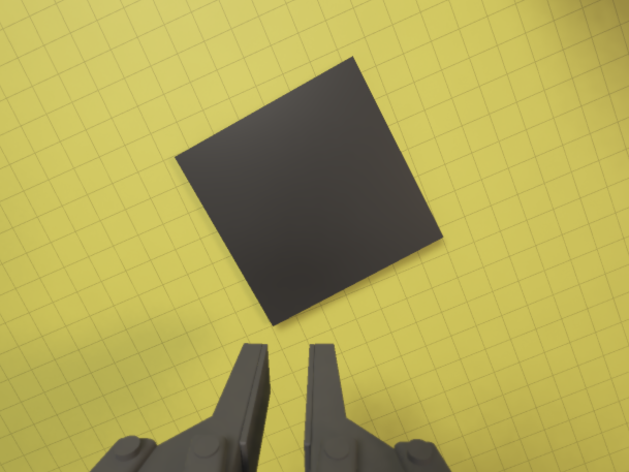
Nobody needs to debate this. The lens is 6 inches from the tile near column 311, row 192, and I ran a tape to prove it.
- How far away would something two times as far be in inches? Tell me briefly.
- That comes to 12 inches.
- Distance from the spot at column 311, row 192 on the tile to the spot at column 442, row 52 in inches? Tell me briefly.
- Straight line: 3 inches.
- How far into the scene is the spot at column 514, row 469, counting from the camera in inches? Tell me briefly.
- 7 inches from the camera.
